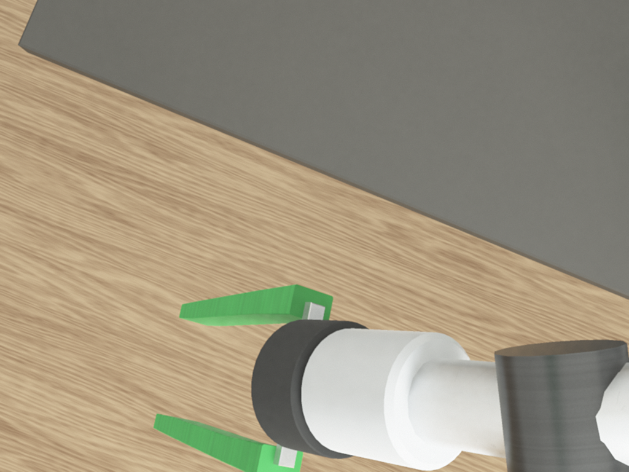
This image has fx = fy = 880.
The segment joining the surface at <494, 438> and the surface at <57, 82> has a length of 55.8 inches.
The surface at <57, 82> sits 63.6 inches from the camera.
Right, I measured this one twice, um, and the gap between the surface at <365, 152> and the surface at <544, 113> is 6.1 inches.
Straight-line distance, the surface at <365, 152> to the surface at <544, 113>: 6.1 inches.
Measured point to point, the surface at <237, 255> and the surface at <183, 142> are 9 inches apart.
